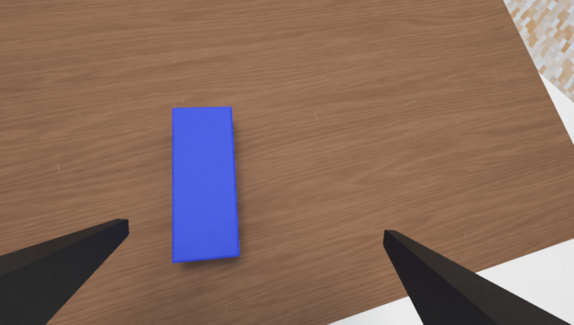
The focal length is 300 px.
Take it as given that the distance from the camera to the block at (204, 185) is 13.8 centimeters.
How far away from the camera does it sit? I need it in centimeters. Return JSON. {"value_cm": 13.8}
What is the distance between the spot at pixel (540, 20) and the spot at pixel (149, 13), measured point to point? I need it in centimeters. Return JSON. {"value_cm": 156.2}
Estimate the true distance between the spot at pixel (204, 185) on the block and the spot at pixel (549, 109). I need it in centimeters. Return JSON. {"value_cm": 23.2}
